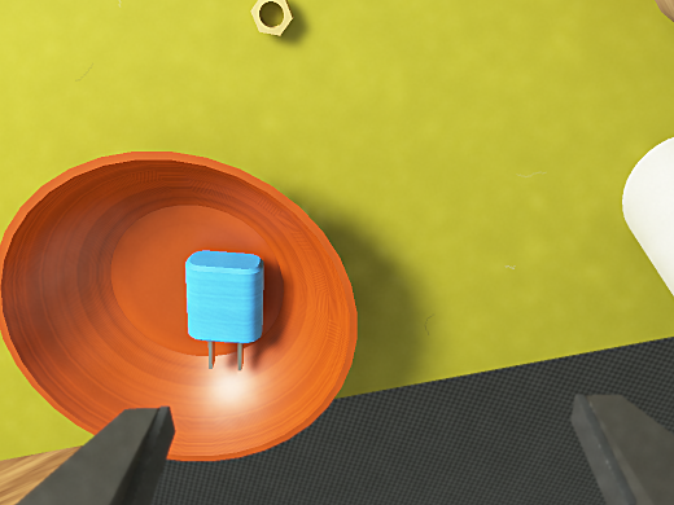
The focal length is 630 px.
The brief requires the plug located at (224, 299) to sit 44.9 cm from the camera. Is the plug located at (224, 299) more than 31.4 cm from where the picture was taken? no
